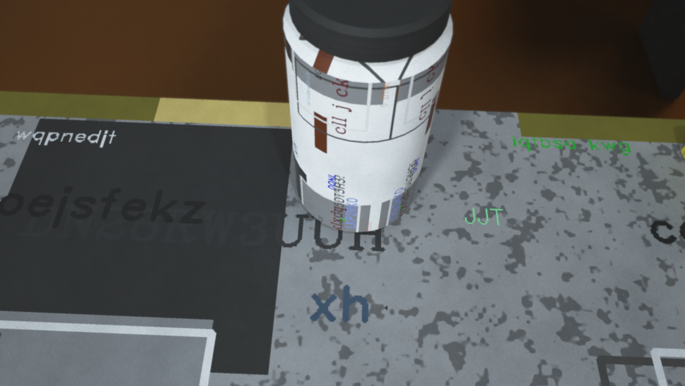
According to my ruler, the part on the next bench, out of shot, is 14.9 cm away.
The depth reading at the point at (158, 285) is 27.7 cm.
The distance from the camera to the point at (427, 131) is 24.8 cm.
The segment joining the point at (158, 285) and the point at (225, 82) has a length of 106.5 cm.
